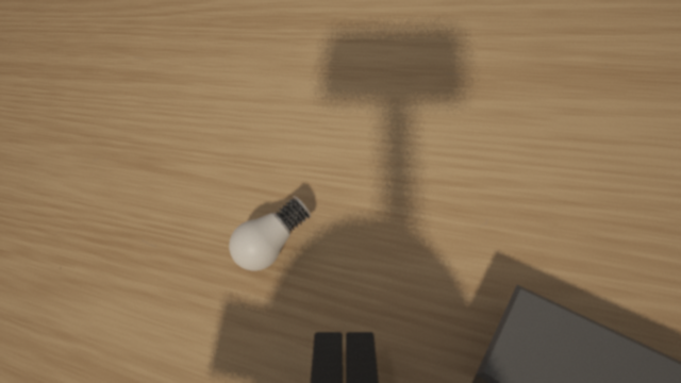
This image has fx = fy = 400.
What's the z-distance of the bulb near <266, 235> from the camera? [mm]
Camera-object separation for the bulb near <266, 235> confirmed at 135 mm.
135 mm.
